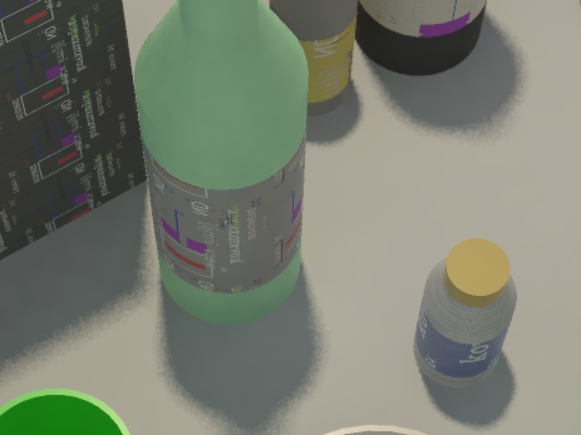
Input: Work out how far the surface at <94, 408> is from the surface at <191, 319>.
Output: 4.5 inches.
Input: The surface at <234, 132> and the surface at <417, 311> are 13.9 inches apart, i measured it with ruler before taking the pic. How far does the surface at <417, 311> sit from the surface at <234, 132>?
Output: 13.9 inches.
